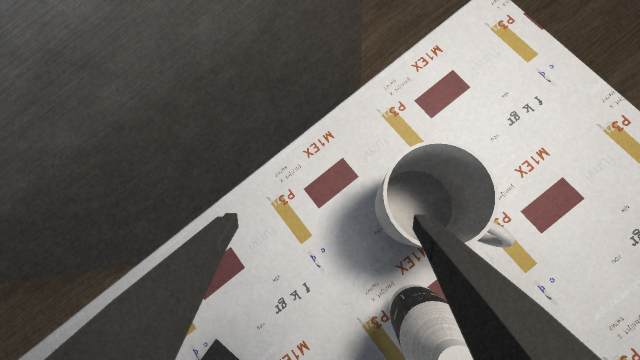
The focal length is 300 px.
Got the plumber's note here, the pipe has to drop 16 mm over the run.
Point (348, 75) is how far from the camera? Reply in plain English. 977 mm from the camera.
